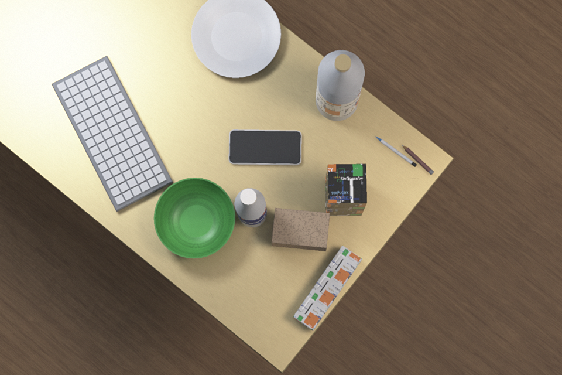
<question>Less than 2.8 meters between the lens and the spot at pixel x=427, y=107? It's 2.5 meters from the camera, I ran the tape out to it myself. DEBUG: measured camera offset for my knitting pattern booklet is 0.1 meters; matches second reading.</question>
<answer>Yes.</answer>
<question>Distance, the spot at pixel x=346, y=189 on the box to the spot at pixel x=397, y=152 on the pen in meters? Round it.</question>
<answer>Roughly 0.2 meters.</answer>
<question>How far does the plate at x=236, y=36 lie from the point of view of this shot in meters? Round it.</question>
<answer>Roughly 1.9 meters.</answer>
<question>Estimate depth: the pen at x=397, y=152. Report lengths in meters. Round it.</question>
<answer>Roughly 1.9 meters.</answer>
